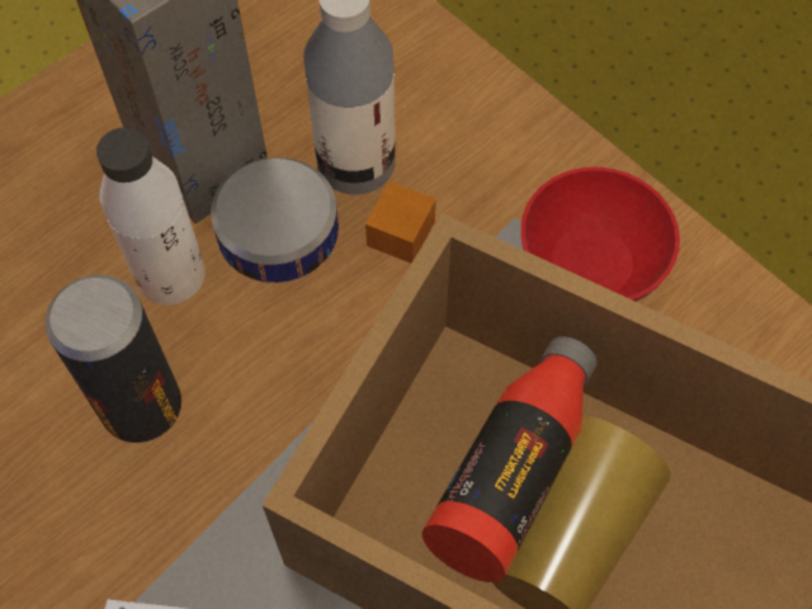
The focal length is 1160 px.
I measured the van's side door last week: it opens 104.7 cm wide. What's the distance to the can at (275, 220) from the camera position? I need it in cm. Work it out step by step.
True span: about 8.2 cm
Endpoints: (214, 230), (336, 210)
Apparent span = sqrt((336 - 214)^2 + (230 - 210)^2) = 124 px
Depth = focal length * true span / apparent span = 1160 * 8.2 / 124 = 76.7 cm
